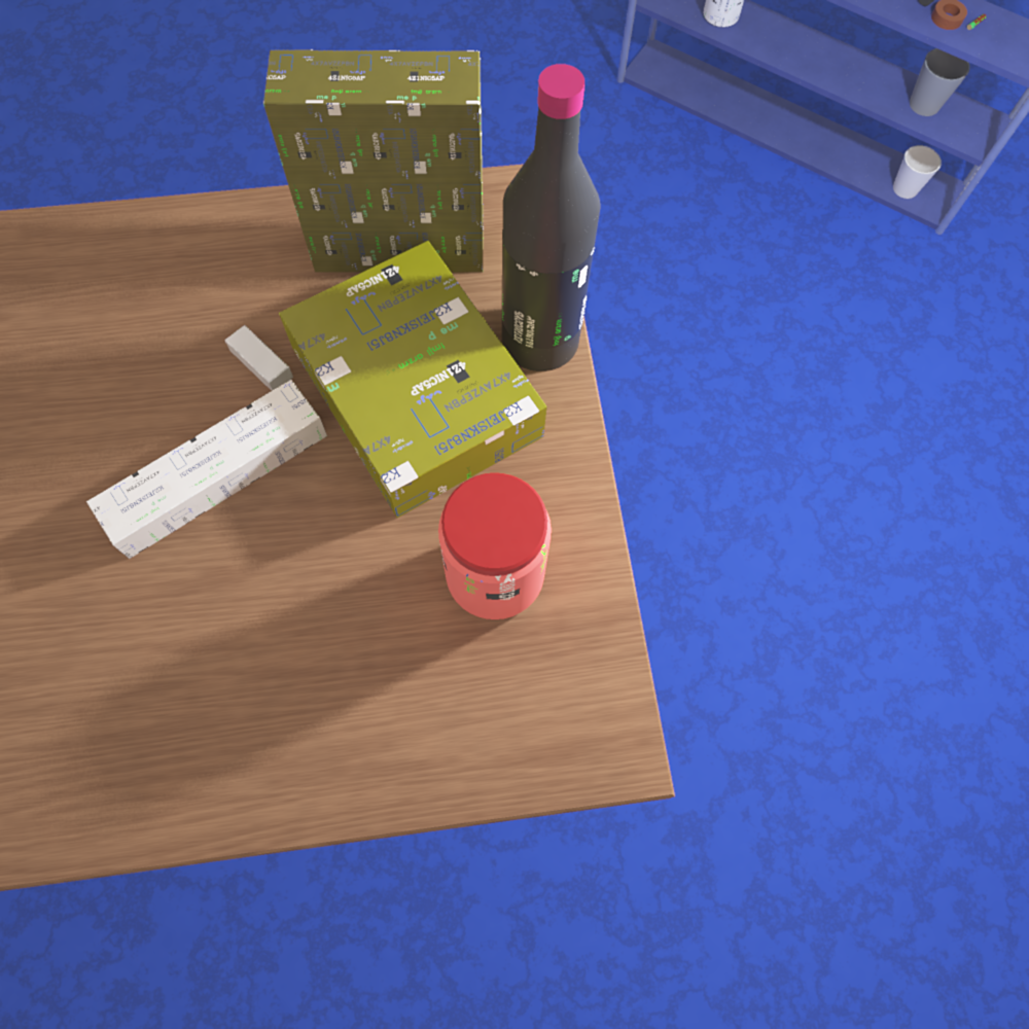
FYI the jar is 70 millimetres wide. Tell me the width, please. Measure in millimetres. 70
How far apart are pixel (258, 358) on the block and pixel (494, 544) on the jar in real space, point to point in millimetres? 290
